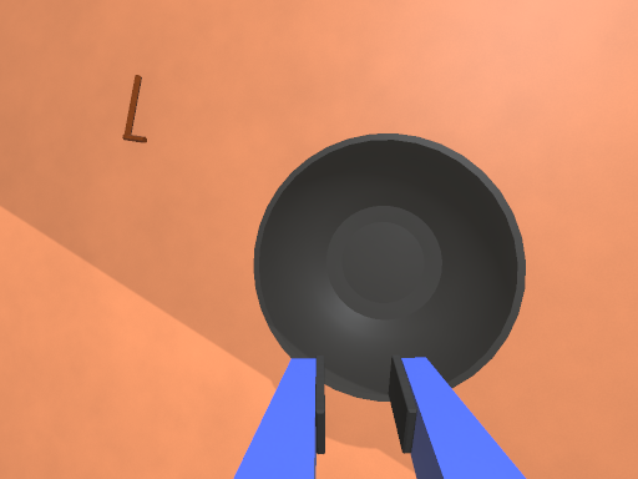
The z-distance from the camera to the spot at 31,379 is 0.257 m.
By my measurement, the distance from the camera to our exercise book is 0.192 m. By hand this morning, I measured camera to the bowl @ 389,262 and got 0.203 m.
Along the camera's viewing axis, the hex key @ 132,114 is 0.258 m out.
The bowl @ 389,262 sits 0.203 m from the camera.
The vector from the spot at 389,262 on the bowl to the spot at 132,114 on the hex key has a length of 0.228 m.
